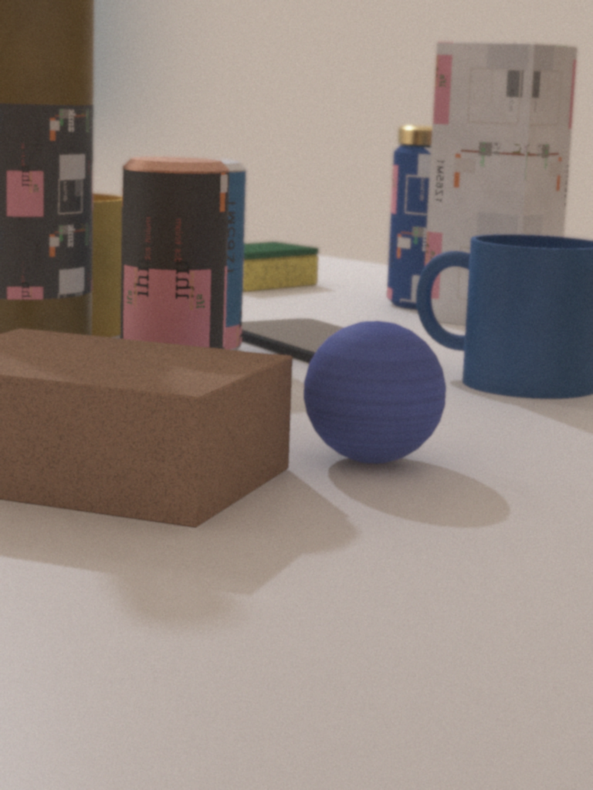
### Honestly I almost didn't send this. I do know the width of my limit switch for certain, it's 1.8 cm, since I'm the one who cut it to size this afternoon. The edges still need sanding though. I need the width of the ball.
6.5 cm

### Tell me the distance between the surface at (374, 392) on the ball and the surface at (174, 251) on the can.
13.1 cm

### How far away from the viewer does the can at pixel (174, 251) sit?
74.3 cm

